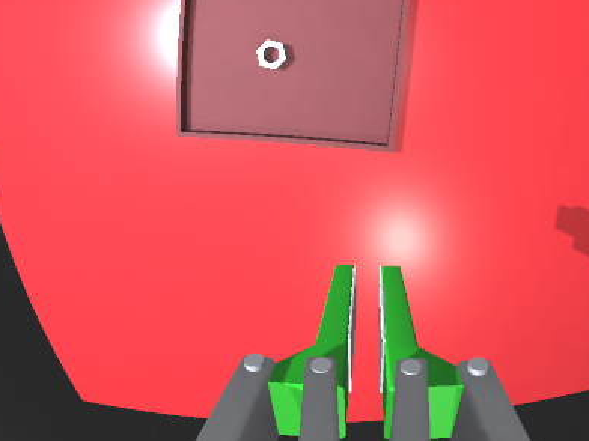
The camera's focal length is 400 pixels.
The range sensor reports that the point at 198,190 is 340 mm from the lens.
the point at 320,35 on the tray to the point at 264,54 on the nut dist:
43 mm
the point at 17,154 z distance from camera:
362 mm
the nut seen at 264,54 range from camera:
281 mm
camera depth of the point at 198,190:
340 mm
